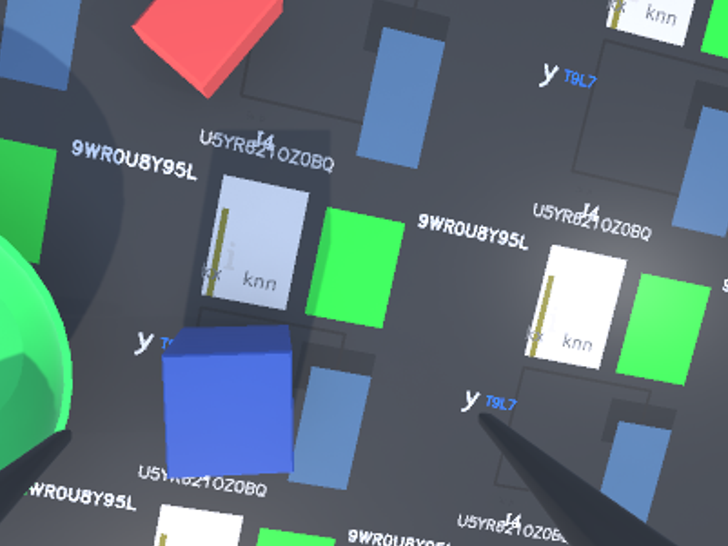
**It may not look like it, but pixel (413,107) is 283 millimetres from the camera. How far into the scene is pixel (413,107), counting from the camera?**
283 millimetres

